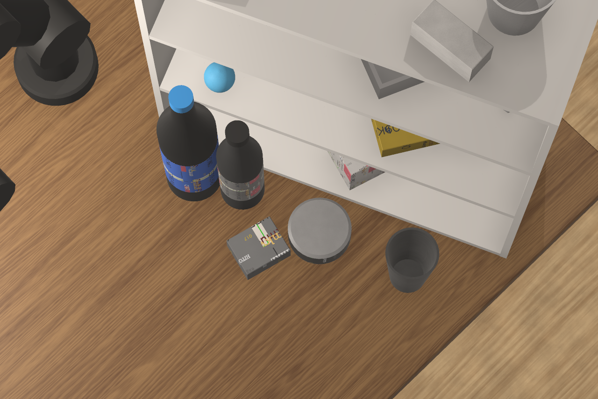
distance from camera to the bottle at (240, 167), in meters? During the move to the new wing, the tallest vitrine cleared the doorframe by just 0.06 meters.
2.34 meters
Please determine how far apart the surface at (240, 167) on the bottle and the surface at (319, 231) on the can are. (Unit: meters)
0.17 meters
